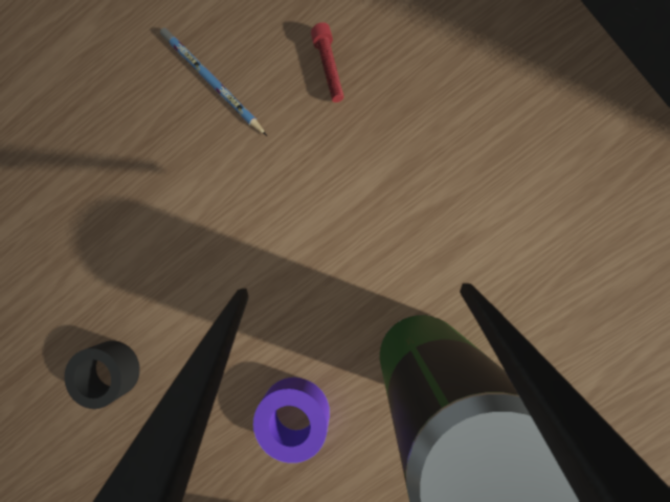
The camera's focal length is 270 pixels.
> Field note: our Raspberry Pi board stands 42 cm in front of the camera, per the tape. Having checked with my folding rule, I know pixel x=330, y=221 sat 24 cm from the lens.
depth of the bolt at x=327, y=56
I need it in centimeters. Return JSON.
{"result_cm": 22}
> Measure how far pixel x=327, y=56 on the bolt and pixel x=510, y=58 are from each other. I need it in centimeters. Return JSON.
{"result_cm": 15}
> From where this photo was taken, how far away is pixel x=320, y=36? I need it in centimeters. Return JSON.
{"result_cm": 22}
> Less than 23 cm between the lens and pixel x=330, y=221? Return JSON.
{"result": false}
